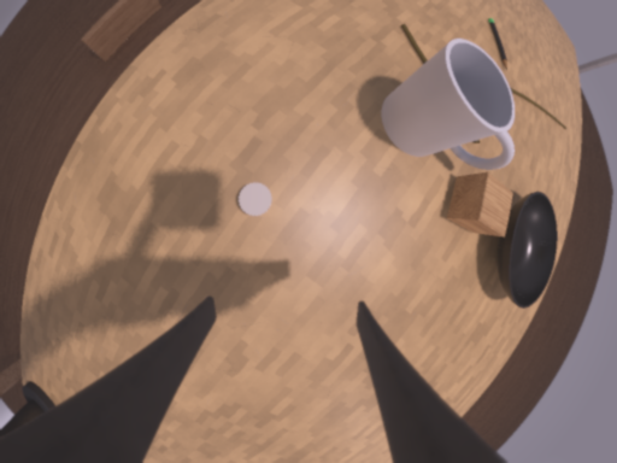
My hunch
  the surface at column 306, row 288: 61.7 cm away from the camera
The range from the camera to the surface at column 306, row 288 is 18.7 cm.
